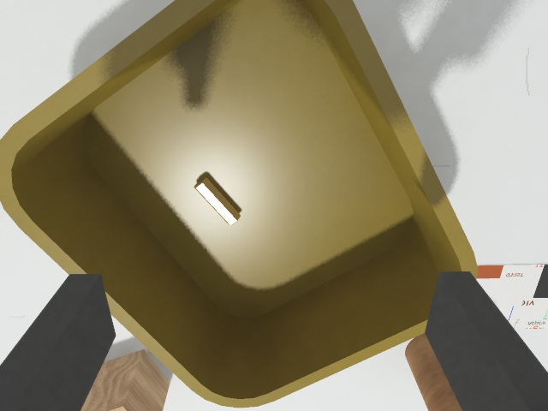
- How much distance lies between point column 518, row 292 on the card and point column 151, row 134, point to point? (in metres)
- Straight line: 0.253 metres.
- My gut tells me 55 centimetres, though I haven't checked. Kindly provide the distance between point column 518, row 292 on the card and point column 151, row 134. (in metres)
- Somewhere around 0.253 metres.
